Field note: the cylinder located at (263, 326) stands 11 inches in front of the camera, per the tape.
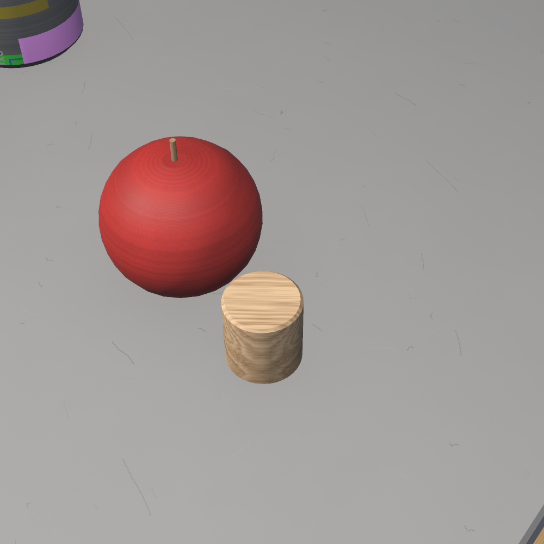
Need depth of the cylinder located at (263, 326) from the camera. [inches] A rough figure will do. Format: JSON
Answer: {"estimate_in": 11}
